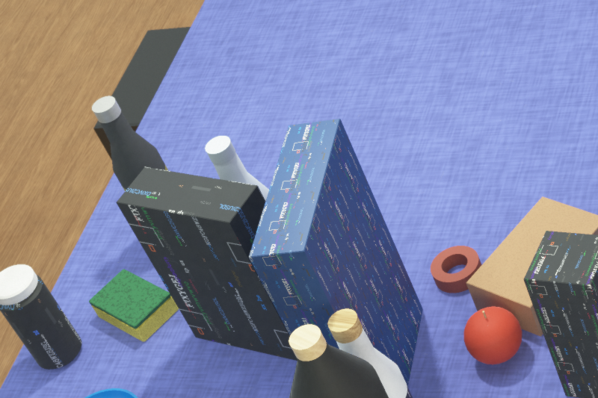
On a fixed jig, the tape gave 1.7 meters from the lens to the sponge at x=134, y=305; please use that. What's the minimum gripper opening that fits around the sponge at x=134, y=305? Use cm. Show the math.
Distance from the camera ≈ 170.0 cm (given)
Endpoints: (120, 329), (147, 280)
Apparent size = sqrt((147 - 120)^2 + (329 - 280)^2) = 56 px
Focal length ≈ 1600 px
Real size = distance from the camera * apparent size / focal length = 170.0 * 56 / 1600 = 6.0 cm
